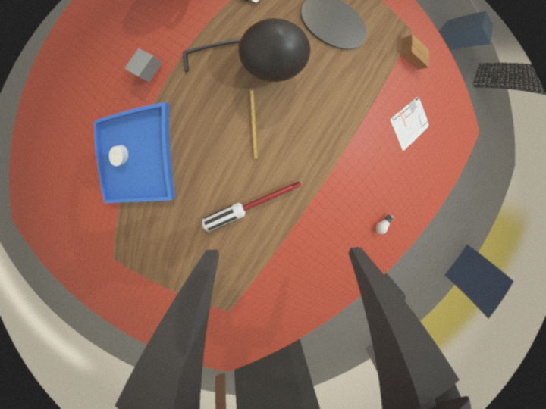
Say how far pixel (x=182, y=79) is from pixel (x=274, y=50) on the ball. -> approx. 0.112 metres
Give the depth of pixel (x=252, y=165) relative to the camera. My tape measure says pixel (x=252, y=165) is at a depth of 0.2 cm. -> Roughly 0.2 metres. The 0.2 cm figure must have the wrong number or unit.
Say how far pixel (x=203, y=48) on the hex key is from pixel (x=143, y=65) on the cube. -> approx. 0.067 metres
